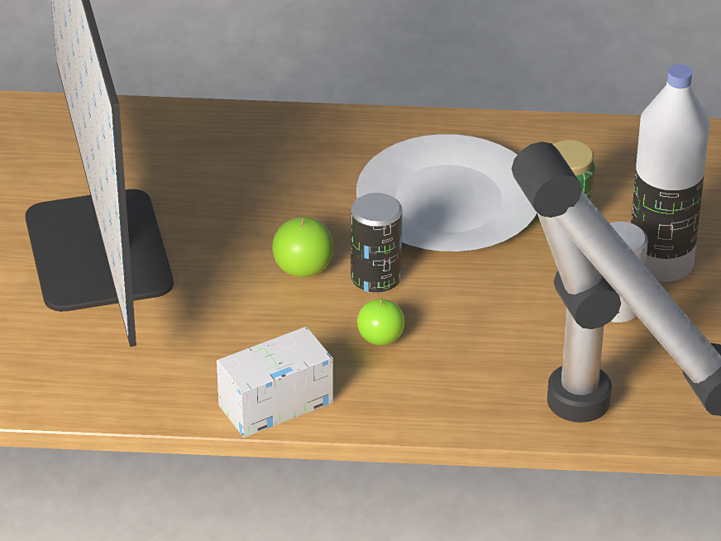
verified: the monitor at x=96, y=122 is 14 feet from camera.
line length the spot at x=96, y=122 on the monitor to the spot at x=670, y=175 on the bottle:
3 feet.
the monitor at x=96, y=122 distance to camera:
14 feet.
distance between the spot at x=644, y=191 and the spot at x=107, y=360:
3 feet.
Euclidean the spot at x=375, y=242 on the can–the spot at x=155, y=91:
8 feet.
